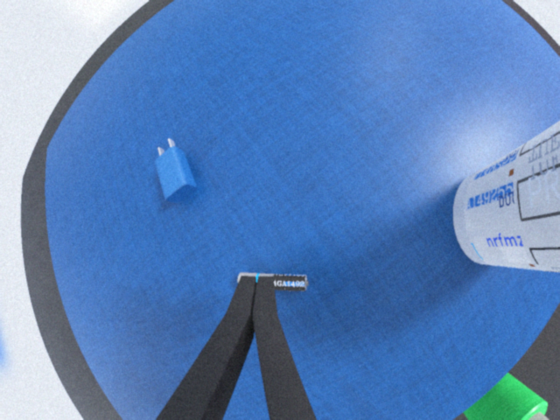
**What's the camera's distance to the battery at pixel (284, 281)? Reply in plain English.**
Along the camera's viewing axis, the battery at pixel (284, 281) is 12.8 cm out.

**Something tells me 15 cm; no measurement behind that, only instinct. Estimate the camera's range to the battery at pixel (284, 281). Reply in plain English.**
The distance from the camera to the battery at pixel (284, 281) is 12.8 cm.

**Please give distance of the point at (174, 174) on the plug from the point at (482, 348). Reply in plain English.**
A string stretched from the point at (174, 174) on the plug to the point at (482, 348) would measure 28.3 cm.

